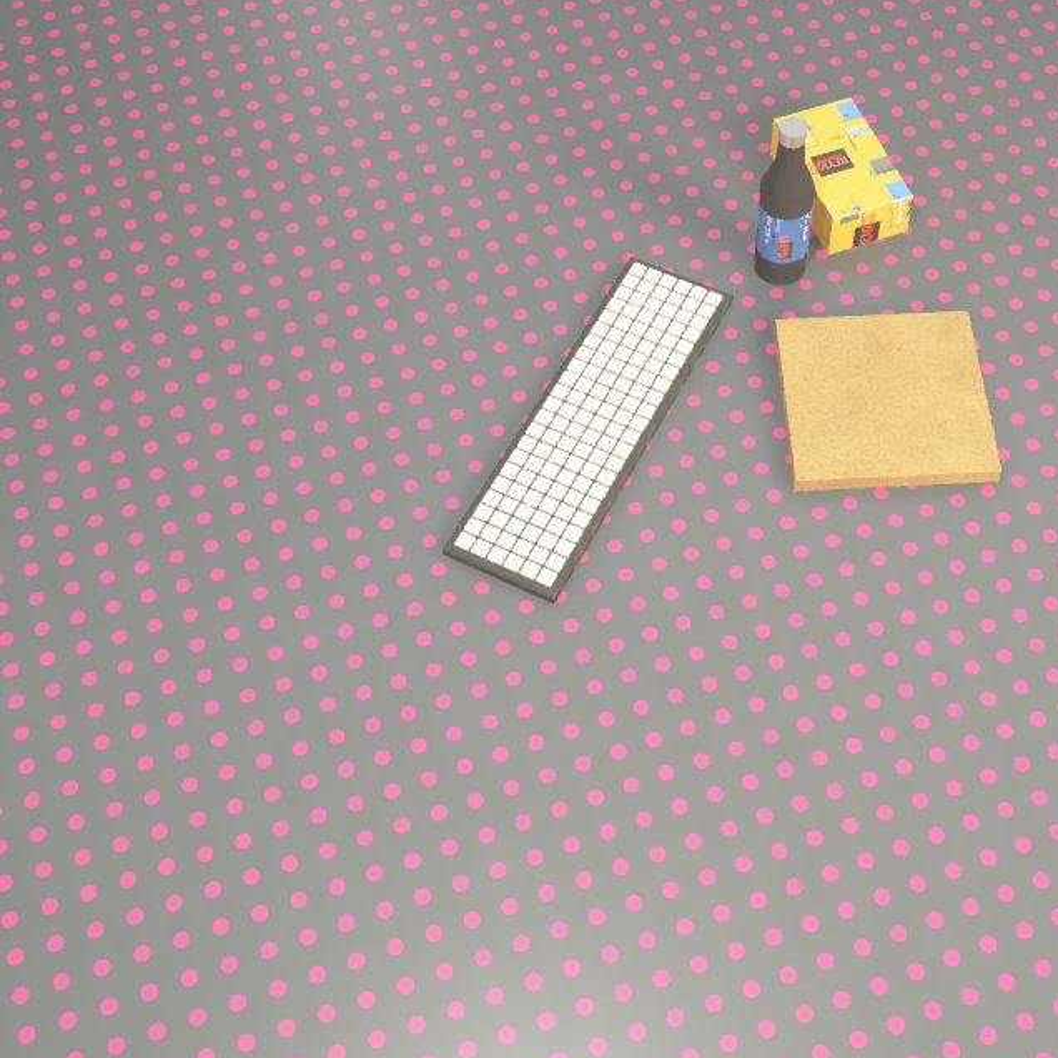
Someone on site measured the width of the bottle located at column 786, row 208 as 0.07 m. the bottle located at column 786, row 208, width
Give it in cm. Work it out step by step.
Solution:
Actual span: about 7.0 cm (from the question)
So the width is 7.0 cm.
